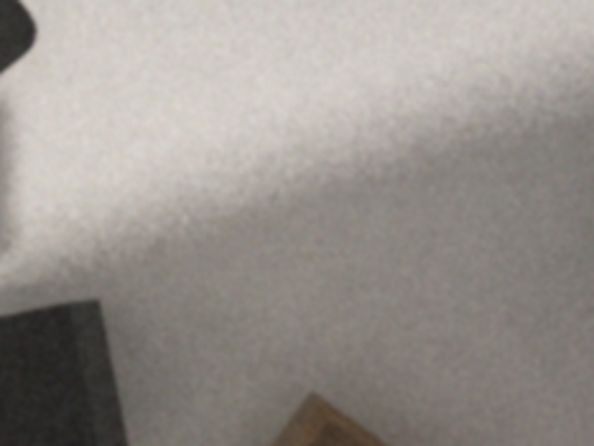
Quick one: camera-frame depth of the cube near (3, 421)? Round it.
It's roughly 7 inches from the lens.
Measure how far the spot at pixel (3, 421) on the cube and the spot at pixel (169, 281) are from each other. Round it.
The distance is about 3 inches.
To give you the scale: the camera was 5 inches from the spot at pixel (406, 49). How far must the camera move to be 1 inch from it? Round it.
Going by the figure you gave, it's 4 inches.
